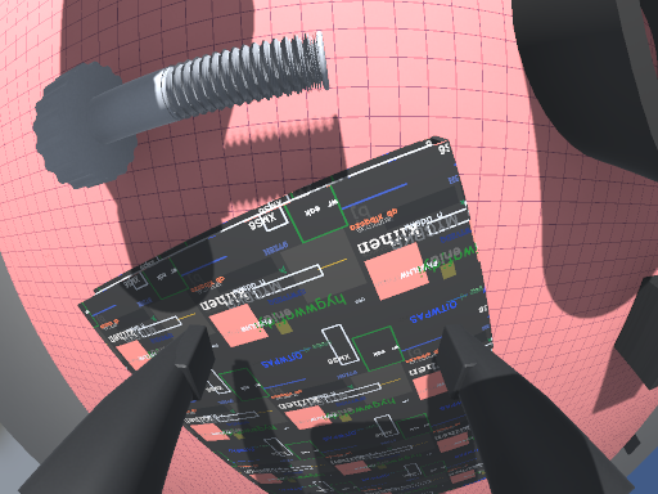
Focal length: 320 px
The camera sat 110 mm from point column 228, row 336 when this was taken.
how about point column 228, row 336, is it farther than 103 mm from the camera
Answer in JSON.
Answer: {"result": true}
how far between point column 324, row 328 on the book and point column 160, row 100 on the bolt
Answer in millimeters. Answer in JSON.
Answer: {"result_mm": 86}
